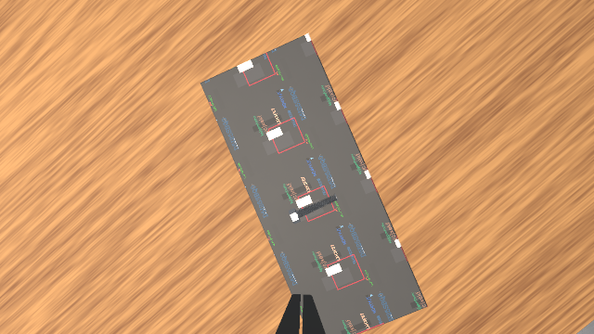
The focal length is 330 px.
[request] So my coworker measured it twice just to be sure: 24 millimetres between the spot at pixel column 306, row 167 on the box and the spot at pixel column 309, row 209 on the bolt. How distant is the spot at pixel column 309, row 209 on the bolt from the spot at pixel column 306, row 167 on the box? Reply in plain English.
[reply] Straight line: 24 millimetres.
